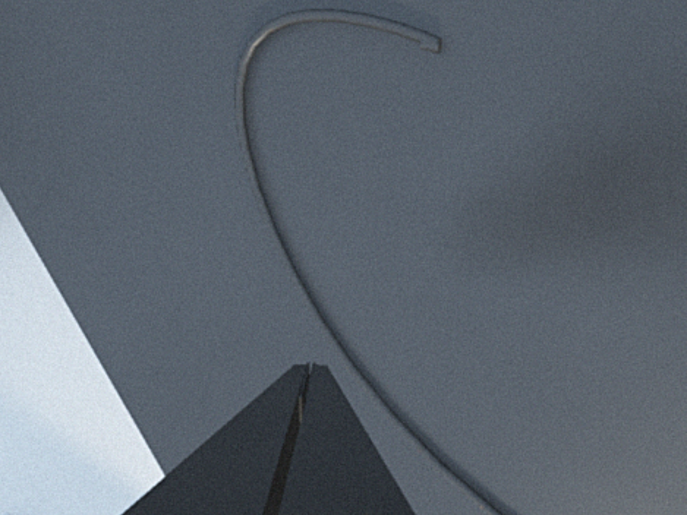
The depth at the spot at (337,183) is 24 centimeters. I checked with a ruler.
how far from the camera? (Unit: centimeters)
24 centimeters
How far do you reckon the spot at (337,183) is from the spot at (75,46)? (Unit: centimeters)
16.9 centimeters
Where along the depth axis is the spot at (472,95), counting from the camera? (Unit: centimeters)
20.5 centimeters
